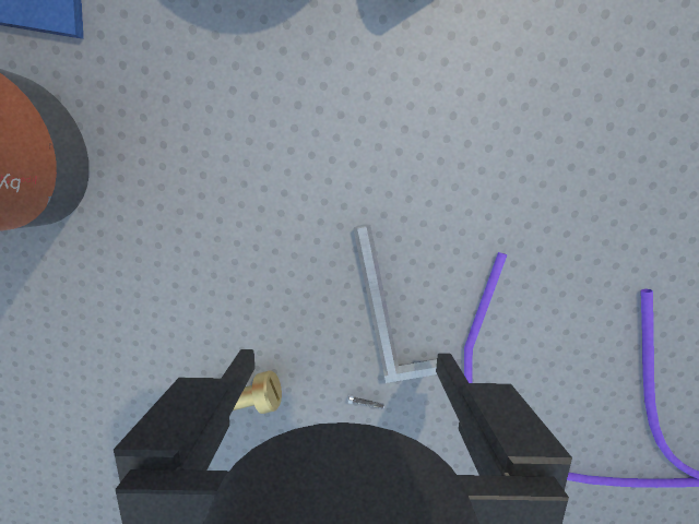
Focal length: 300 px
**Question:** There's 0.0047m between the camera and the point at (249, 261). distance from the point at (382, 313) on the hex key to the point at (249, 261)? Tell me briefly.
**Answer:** About 0.068m apart.

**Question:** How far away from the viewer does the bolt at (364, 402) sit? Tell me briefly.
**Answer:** Somewhere near 0.155m.

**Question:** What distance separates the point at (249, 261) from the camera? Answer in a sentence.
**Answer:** About 0.141m, going by the photo. Is 0.0047m a typo?

